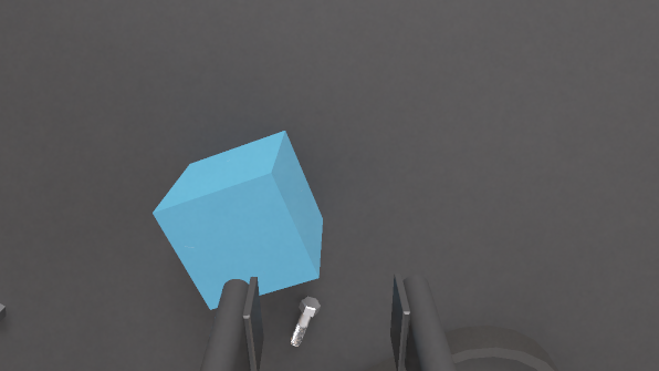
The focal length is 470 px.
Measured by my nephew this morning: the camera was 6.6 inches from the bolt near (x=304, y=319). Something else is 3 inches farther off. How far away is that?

9.6 inches

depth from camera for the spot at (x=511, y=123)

5.6 inches

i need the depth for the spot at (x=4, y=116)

5.6 inches

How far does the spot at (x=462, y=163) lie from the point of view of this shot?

5.8 inches

